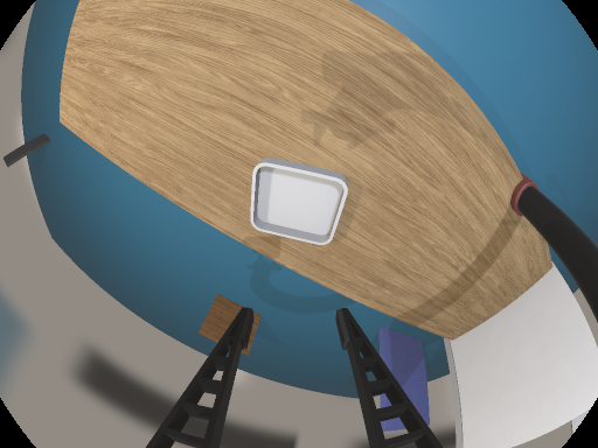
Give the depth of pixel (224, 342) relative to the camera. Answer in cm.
It's roughly 8.2 cm from the lens.
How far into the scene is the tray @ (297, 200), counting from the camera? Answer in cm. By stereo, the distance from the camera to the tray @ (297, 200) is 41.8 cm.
Based on your figure, 41.8 cm.
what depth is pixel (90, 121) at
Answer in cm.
The camera is 36.2 cm from pixel (90, 121).
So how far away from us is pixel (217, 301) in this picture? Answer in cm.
Depth: 182.5 cm.
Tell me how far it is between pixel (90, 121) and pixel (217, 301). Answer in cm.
179.2 cm
